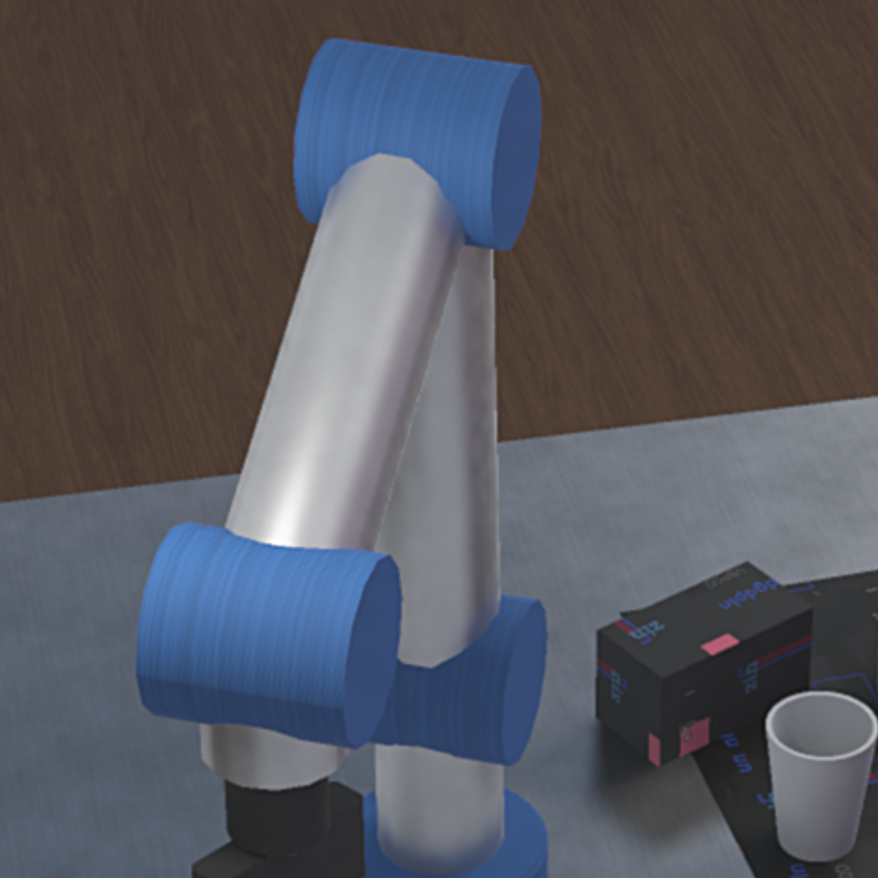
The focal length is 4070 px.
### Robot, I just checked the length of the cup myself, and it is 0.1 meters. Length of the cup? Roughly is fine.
0.1 meters end to end.

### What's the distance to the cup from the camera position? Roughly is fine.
The camera is 2.4 meters from the cup.

